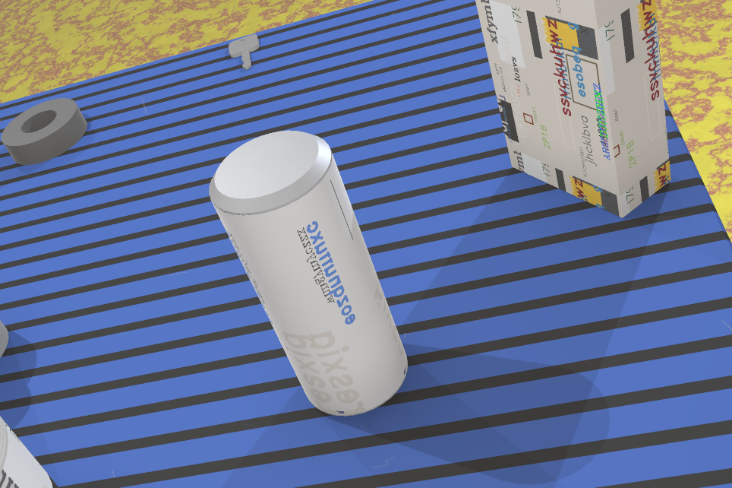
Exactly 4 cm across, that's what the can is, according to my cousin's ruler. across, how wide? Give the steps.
Actual span ≈ 4.0 cm (as stated)
So the width is 4.0 cm.
